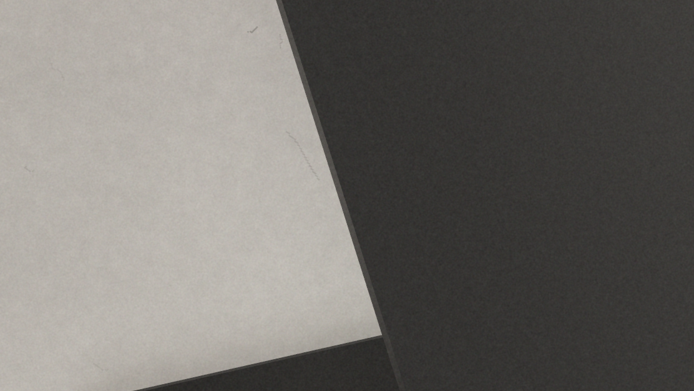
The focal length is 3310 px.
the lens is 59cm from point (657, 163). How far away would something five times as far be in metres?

2.95 m

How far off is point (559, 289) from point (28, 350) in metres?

0.468 m

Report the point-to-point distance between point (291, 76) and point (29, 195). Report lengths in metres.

0.106 m

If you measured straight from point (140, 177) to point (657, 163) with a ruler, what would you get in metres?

0.6 m

